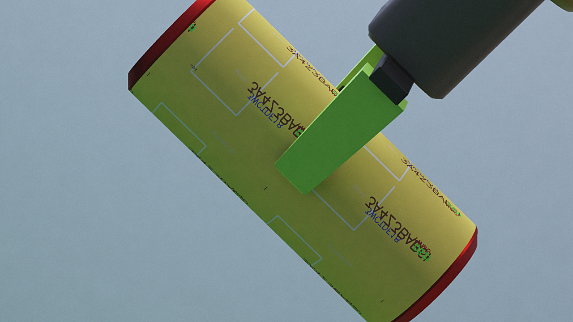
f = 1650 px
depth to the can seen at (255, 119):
573 mm
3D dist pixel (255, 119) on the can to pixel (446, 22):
75 mm
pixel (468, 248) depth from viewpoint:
585 mm
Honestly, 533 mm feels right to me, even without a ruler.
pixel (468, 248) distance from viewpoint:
585 mm
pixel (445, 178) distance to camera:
3660 mm
